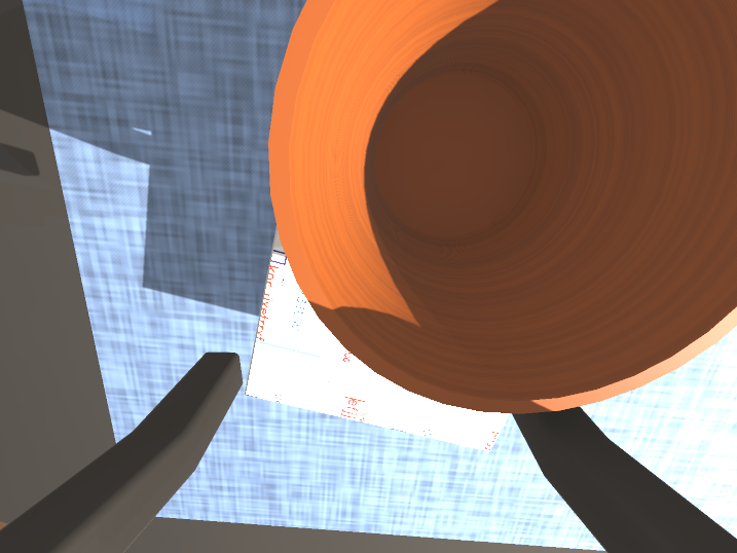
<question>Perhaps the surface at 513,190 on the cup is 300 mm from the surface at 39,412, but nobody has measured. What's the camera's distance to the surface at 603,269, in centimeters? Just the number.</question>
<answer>8.3</answer>
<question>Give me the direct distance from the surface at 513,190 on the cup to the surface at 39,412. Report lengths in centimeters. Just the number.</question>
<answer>36.2</answer>
